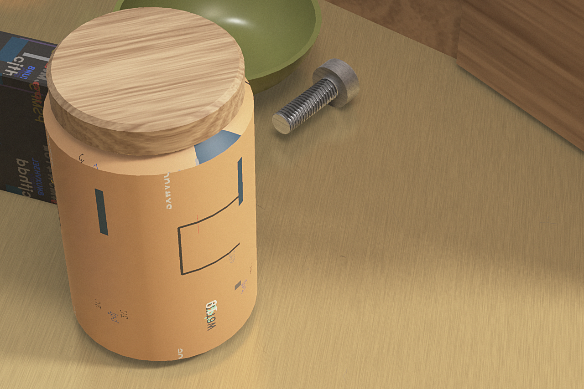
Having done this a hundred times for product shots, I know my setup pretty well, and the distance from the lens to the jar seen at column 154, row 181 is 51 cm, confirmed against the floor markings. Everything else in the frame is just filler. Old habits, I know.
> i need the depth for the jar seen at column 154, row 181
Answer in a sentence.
Relative to the camera, the jar seen at column 154, row 181 sits at a depth of 51 cm.
